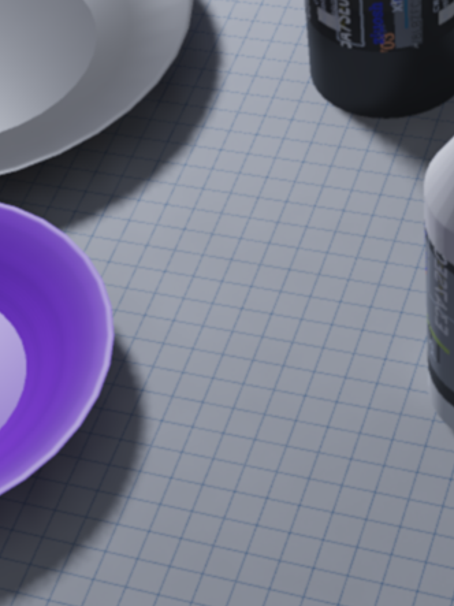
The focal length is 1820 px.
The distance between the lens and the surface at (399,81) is 82.8 cm.
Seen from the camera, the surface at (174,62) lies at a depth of 88.7 cm.
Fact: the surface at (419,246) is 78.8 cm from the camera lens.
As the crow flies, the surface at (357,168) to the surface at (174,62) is 12 cm.
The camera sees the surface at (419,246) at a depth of 78.8 cm.
